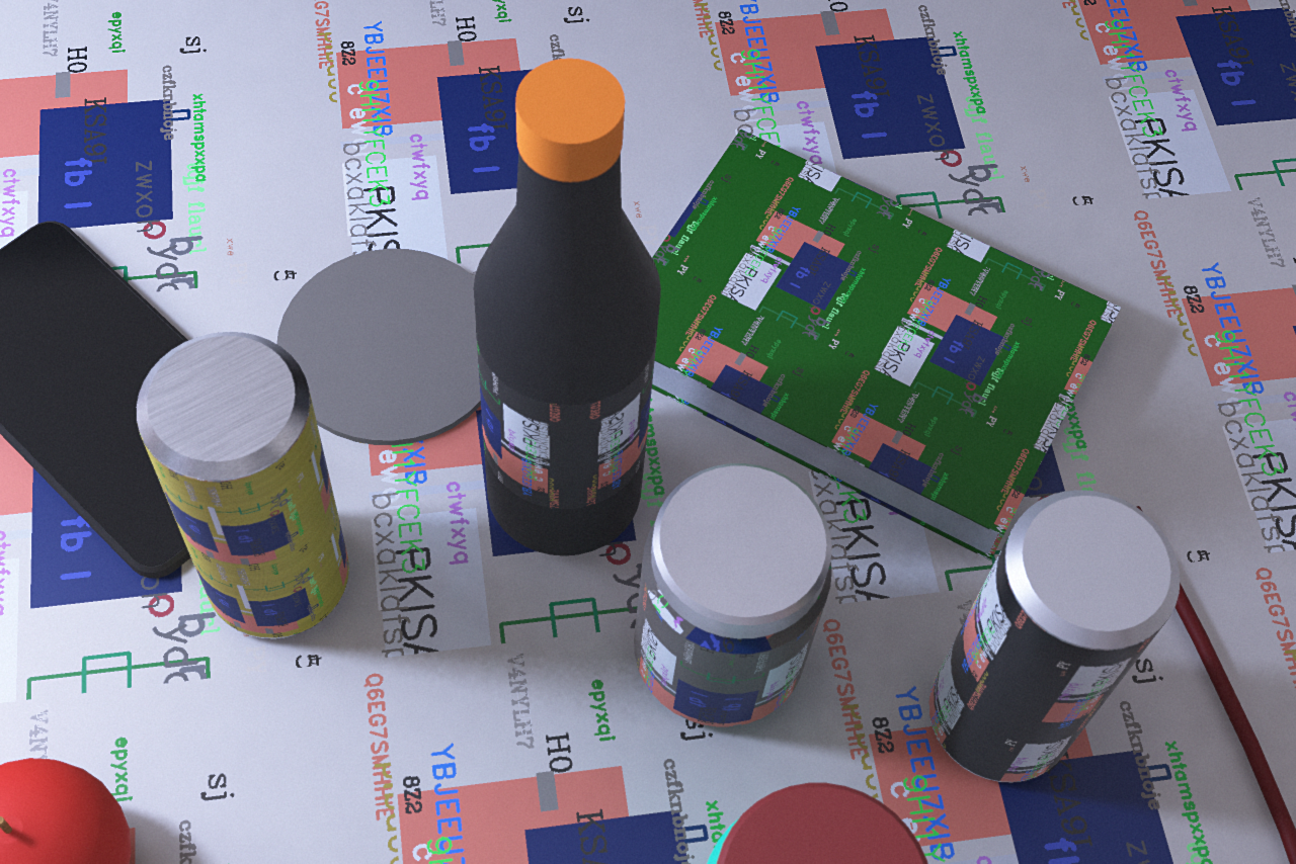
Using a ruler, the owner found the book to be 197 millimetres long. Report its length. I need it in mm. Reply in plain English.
It's 197 millimetres long.
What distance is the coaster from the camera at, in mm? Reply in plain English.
It's 813 millimetres away.
